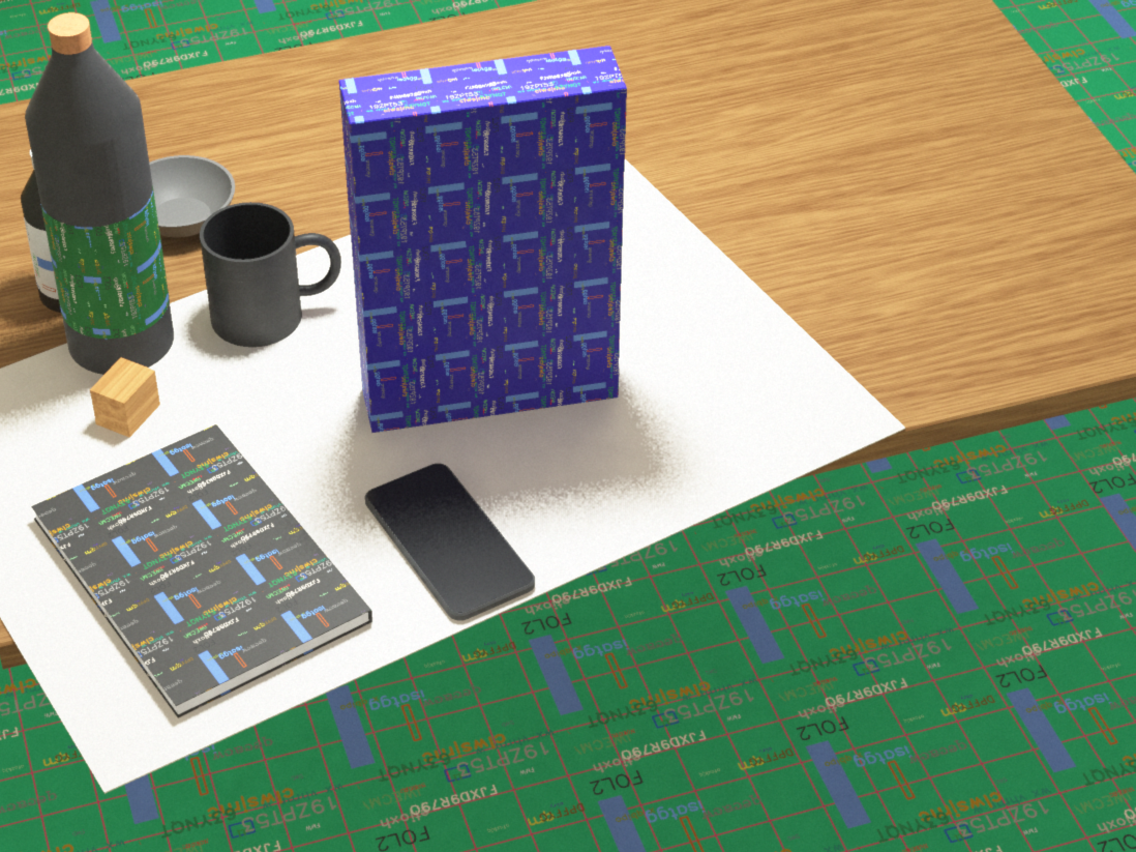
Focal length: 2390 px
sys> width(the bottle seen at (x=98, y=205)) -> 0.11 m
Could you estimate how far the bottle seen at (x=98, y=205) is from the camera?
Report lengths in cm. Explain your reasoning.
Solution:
True size ≈ 11.0 cm, as given
Edge pixels: (40, 201), (151, 183)
Apparent size = √((151 − 40)² + (201 − 183)²) = 112 px
Distance from the camera = focal length × true size ÷ apparent size = 2390 × 11.0 ÷ 112 = 234.7 cm
